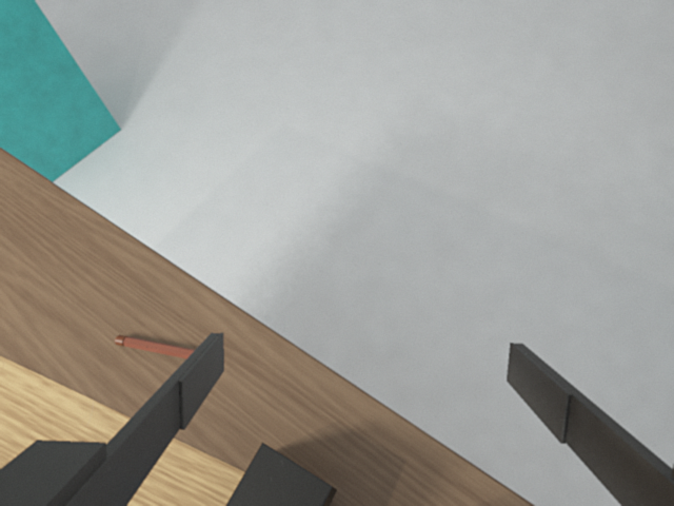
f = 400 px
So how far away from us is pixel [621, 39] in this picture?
Close to 1.672 m.

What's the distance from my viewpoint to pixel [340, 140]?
Close to 1.488 m.

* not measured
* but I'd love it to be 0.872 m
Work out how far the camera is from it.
The depth is 1.488 m.

